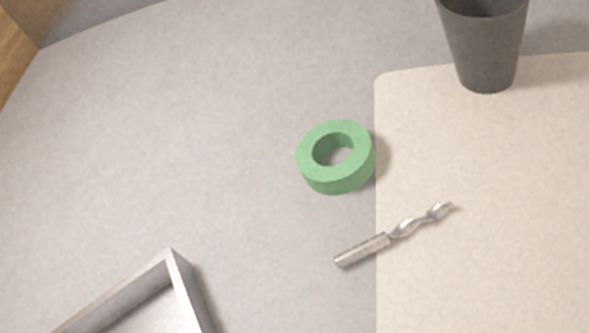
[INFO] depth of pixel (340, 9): 47.4 cm
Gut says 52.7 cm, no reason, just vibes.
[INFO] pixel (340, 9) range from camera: 47.4 cm
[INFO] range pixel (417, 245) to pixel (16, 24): 78.8 cm
